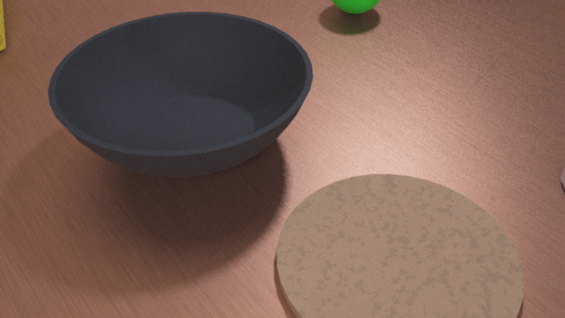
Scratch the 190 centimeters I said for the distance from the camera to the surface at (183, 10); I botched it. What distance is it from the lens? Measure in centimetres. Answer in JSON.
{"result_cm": 41.2}
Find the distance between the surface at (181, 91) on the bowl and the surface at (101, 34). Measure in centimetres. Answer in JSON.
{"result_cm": 5.1}
